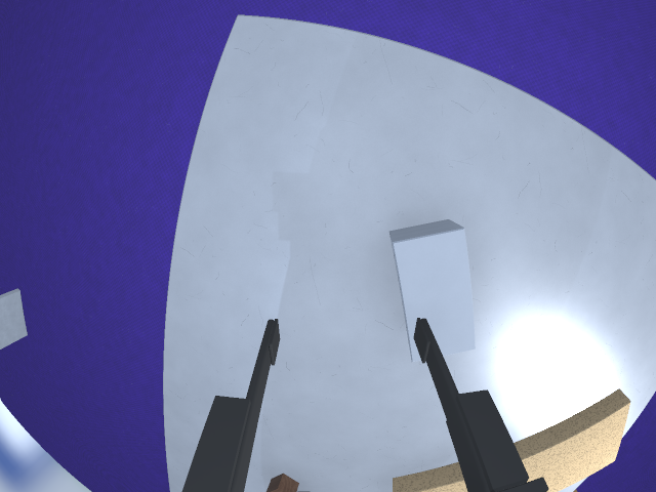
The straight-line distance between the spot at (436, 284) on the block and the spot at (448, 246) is 2 centimeters.
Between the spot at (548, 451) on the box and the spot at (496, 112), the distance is 30 centimeters.
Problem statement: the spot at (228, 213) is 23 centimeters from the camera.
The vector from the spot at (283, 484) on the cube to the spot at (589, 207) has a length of 41 centimeters.
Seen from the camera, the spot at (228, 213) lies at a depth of 23 centimeters.
